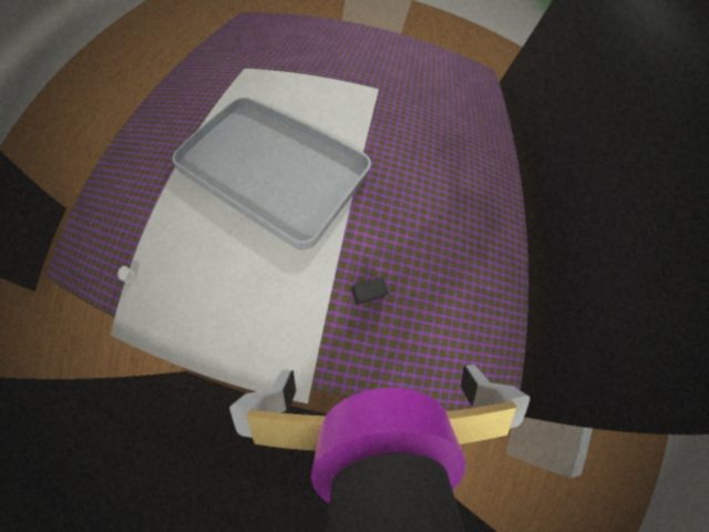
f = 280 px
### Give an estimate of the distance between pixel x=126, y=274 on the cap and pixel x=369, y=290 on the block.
34.1 cm

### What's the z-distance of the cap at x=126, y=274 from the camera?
29.4 cm

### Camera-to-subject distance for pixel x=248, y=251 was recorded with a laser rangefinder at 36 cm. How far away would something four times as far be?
144 cm

